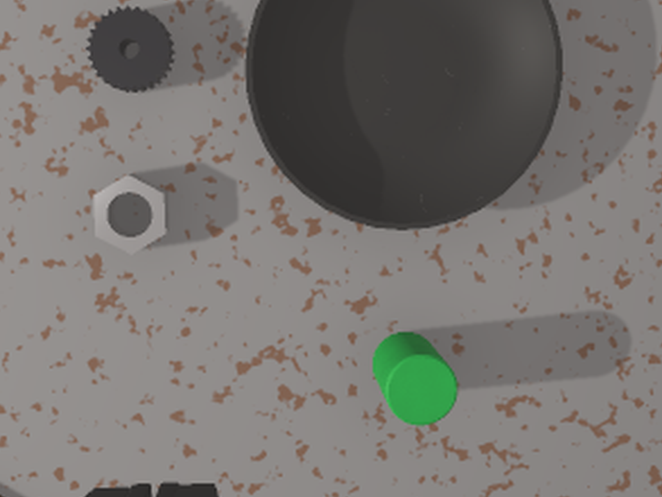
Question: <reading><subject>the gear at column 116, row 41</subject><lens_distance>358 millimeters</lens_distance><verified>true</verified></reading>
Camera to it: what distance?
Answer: 358 millimeters

